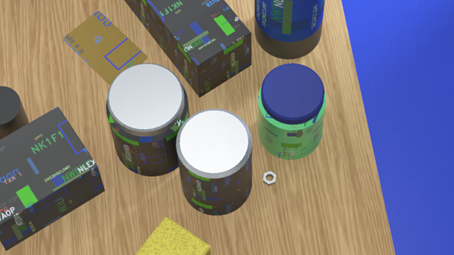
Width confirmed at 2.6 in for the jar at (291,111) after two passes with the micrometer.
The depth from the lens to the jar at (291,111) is 44.2 in.
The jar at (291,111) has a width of 2.6 in.
